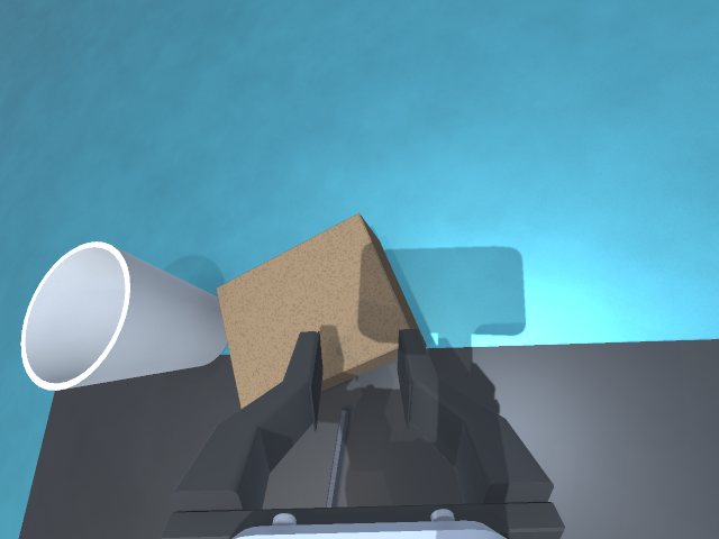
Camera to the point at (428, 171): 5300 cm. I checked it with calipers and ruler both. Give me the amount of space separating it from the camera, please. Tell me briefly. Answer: That 5300 cm doesn't fit this picture. I'd estimate 21 cm.
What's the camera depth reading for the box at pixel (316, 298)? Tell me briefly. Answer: I'd estimate 16.1 cm.
